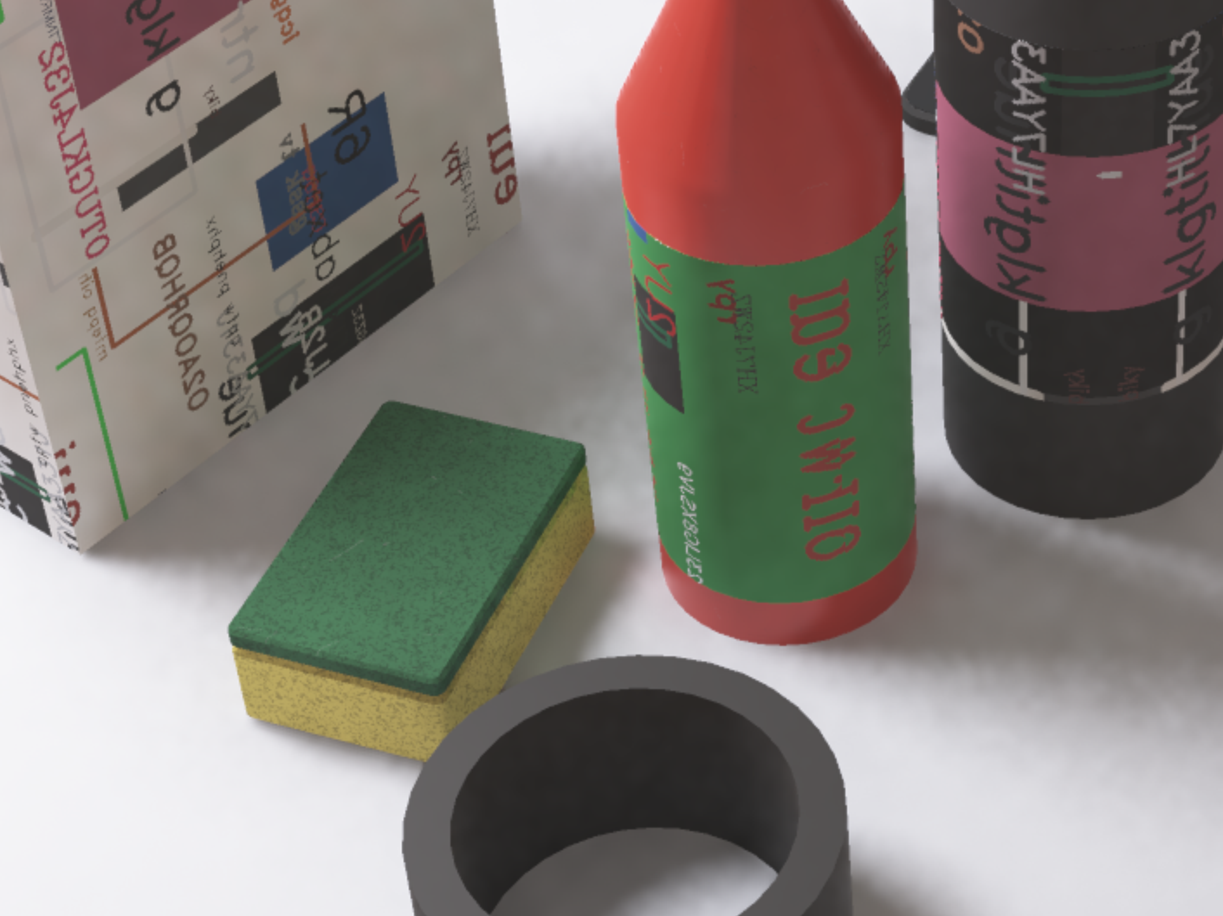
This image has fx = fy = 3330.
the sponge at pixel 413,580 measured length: 9.3 cm
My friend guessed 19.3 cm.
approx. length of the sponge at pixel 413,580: 9.3 cm
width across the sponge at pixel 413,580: 6.4 cm
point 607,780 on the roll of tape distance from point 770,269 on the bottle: 12.6 cm
